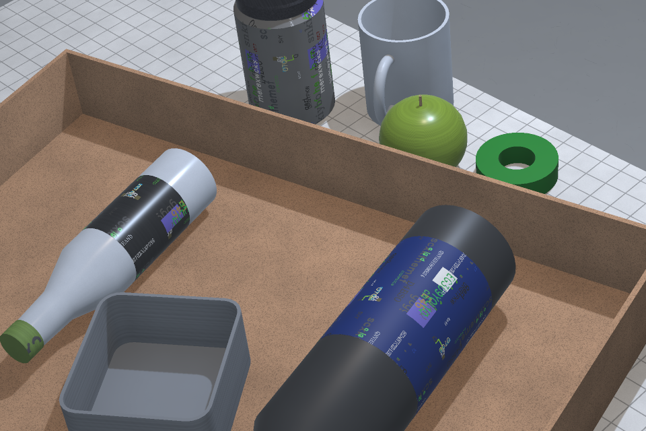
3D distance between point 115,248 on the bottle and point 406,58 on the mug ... 31.4 centimeters
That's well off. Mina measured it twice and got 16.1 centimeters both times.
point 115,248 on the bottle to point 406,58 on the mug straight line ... 16.1 centimeters
